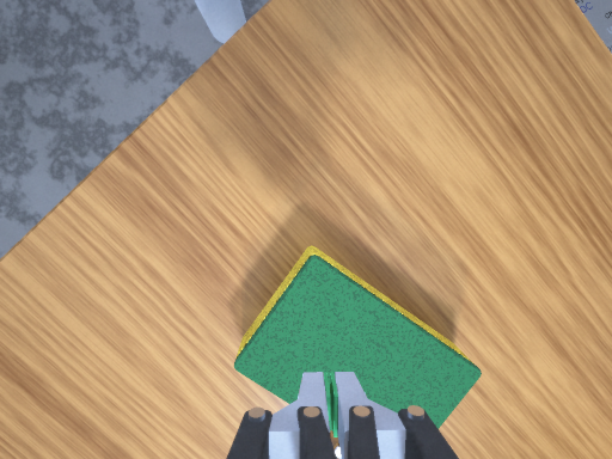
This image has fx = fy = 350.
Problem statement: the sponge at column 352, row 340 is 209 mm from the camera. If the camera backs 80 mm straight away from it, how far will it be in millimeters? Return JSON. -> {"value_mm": 289}
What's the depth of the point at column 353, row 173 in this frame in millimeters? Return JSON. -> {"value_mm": 233}
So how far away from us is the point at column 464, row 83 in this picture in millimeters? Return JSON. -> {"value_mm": 228}
